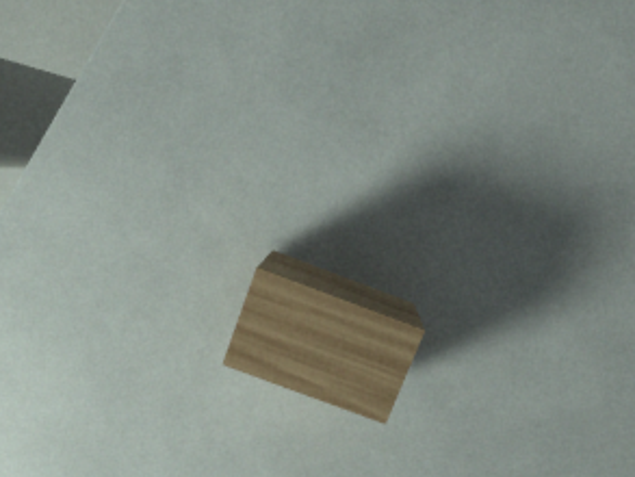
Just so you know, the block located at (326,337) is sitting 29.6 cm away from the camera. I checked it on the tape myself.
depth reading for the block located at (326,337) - 29.6 cm
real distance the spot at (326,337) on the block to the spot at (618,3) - 21.1 cm
